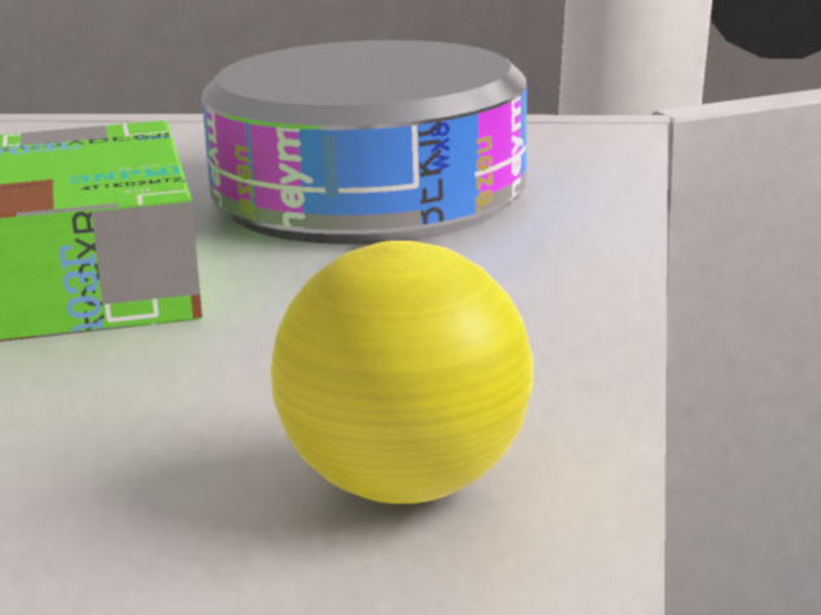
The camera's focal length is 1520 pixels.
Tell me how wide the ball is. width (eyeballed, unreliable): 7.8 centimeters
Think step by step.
Distance ~ 23.9 cm
Edges: (271, 372), (531, 372)
Apparent span = 531 - 271 = 260 px
Real span = distance * apparent span / focal length = 23.9 * 260 / 1520 = 4.1 cm
